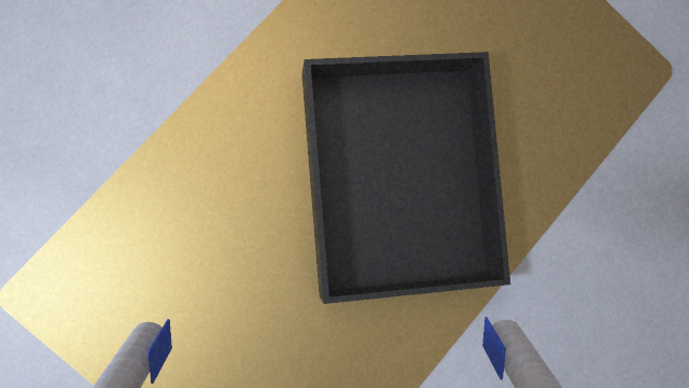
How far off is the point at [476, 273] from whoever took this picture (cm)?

Around 47.4 centimetres.

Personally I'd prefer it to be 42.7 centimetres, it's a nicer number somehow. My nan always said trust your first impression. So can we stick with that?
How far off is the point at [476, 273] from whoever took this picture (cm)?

Around 47.4 centimetres.

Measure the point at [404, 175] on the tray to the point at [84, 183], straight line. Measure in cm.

Around 27.4 centimetres.

